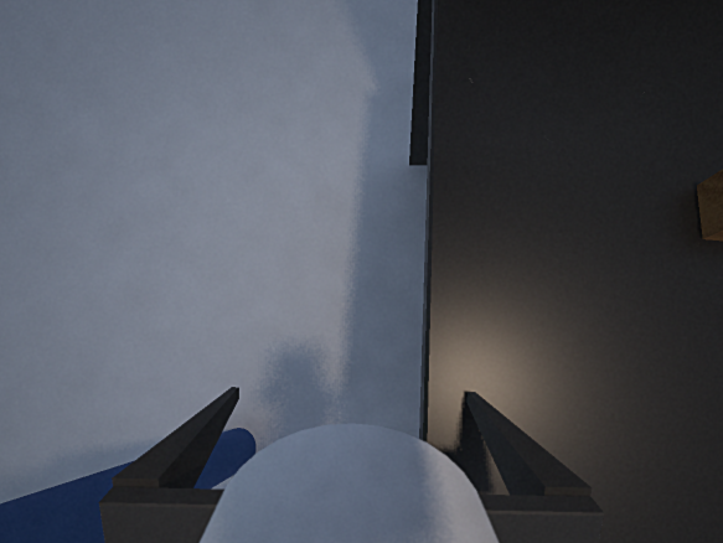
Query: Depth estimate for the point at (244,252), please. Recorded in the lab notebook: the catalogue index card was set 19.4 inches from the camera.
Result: 35.8 inches
